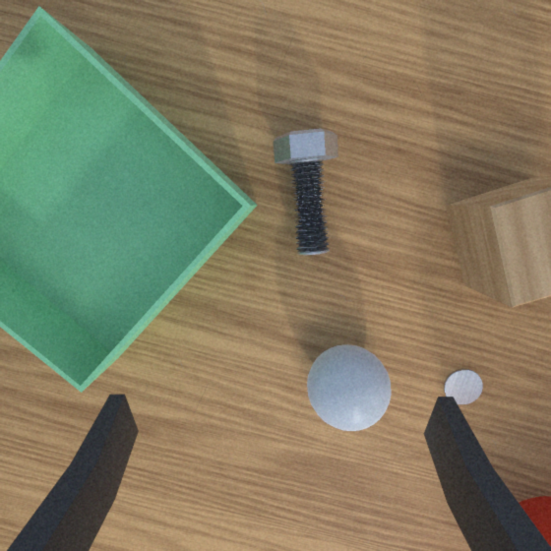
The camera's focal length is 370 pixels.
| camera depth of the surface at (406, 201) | 7.2 inches |
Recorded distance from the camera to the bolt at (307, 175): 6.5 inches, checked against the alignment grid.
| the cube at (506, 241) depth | 5.7 inches |
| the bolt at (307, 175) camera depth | 6.5 inches |
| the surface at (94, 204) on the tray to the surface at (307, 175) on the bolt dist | 4.2 inches |
